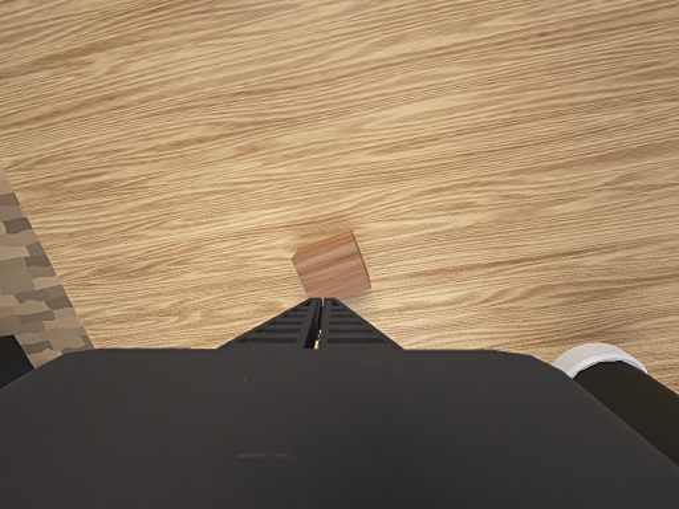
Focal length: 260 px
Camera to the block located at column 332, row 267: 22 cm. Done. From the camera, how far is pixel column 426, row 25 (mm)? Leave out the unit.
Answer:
197
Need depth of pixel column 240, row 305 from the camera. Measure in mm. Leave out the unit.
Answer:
271
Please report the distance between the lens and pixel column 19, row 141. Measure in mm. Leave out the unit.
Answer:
231
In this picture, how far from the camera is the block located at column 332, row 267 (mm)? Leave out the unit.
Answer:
220
